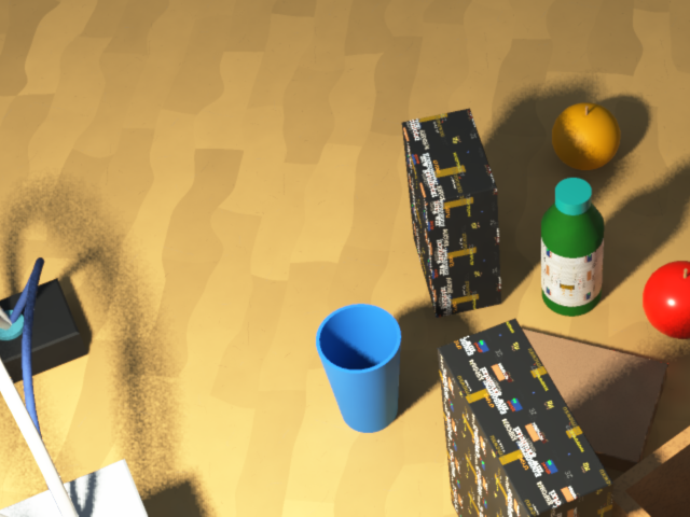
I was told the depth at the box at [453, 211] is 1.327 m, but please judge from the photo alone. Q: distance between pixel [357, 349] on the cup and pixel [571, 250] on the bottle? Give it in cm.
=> around 19.8cm
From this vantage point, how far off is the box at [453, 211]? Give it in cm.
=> around 130.2cm
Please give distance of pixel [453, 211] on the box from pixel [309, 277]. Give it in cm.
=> around 20.2cm
